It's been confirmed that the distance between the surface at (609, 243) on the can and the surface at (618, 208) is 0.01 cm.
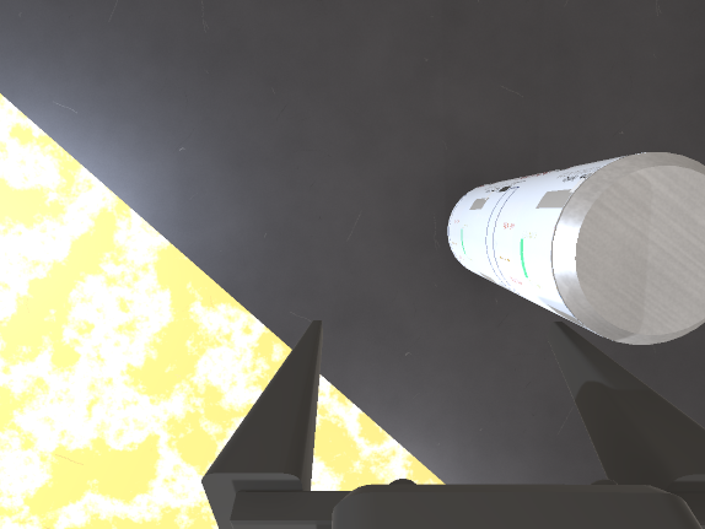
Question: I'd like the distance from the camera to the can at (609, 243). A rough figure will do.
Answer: 0.11 meters

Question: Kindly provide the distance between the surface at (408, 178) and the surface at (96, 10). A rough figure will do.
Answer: 0.19 meters

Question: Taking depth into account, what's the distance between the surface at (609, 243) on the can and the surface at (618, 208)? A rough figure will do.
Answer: 0.01 cm can't be right. It looks like about 0.01 meters.

